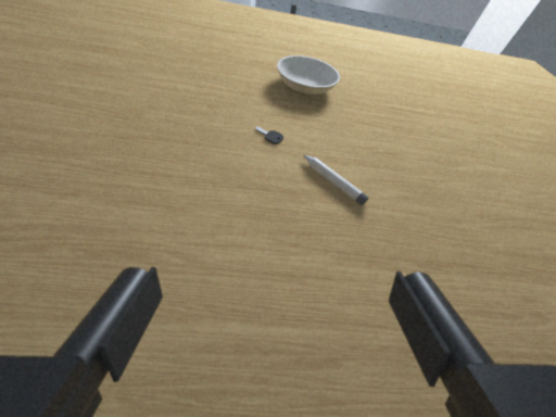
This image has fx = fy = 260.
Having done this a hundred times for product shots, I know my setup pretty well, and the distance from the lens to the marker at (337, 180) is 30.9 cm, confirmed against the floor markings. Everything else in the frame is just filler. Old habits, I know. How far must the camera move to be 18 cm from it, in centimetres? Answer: 12.9 cm
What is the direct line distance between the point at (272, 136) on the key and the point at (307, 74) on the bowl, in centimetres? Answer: 20.1 cm
